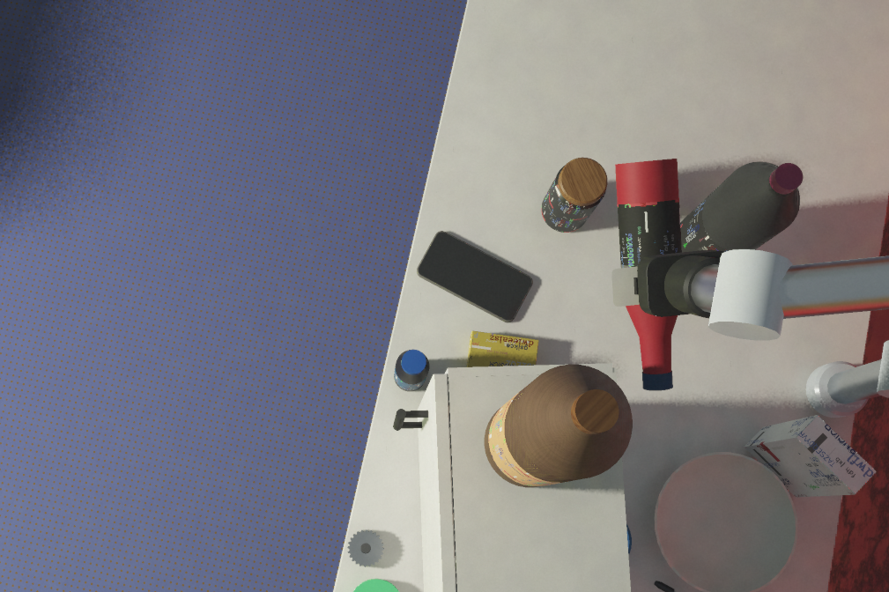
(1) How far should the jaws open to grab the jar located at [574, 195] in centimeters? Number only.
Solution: 6.2
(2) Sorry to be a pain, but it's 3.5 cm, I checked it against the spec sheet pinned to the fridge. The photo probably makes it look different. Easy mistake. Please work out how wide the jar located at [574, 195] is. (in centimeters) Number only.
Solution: 3.5
